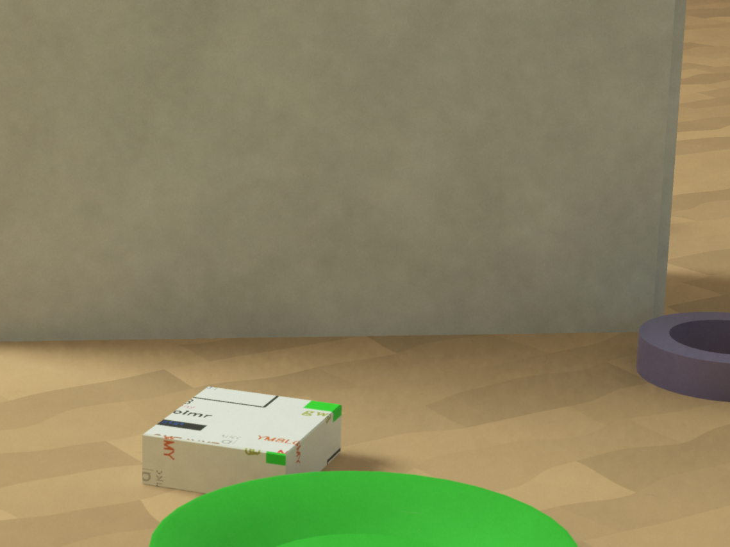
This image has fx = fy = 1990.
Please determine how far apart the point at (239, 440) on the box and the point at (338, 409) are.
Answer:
76 mm
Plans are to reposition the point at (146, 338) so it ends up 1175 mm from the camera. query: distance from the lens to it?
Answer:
1267 mm
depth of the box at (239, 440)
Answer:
1006 mm
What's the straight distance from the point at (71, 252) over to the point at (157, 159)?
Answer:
80 mm
